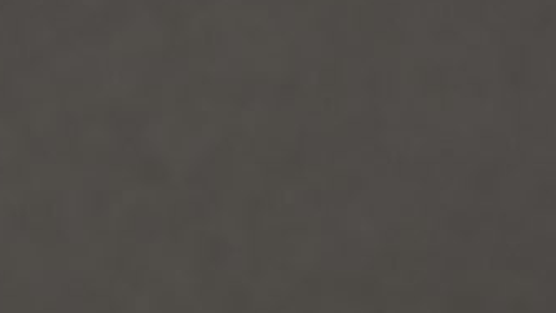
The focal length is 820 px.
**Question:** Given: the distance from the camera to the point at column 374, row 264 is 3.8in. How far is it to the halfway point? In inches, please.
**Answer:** That comes to 1.9in.

